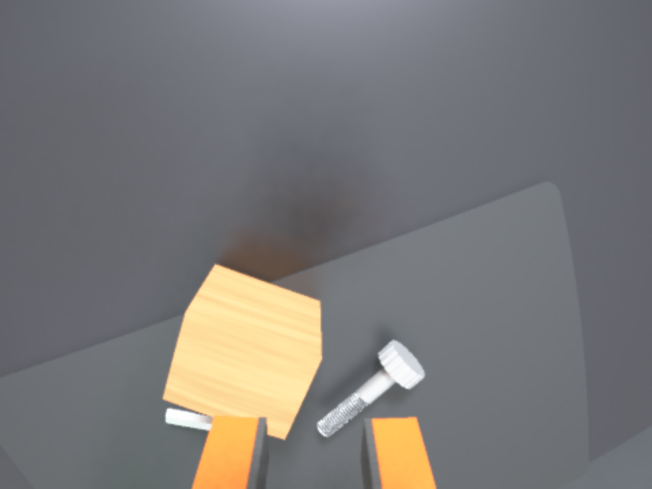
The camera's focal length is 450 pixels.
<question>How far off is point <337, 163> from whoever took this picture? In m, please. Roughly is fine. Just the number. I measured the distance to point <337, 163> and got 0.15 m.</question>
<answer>0.15</answer>
